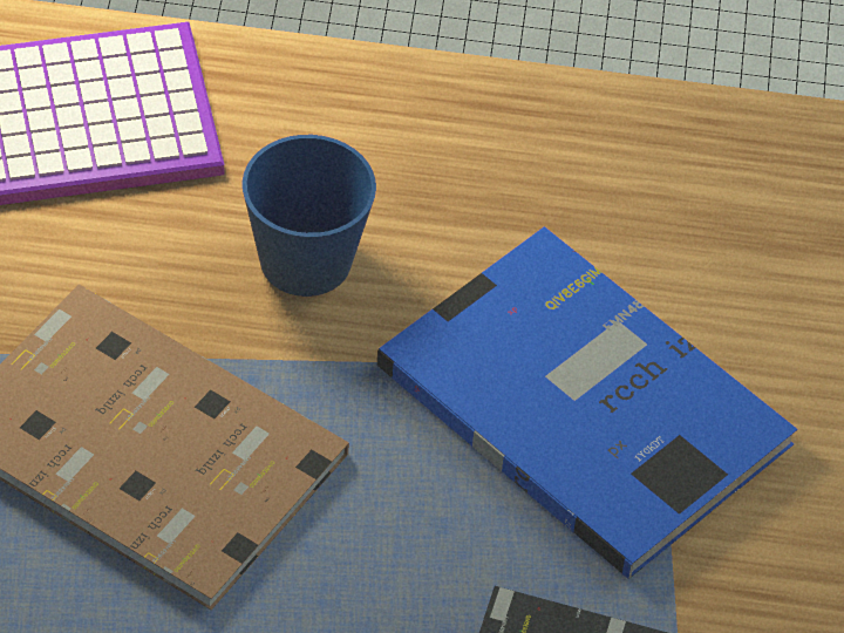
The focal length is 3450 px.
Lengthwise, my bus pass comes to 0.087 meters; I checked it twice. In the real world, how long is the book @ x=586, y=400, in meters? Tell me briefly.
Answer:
0.22 meters.
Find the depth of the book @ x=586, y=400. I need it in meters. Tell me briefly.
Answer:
Approximately 2.14 meters.
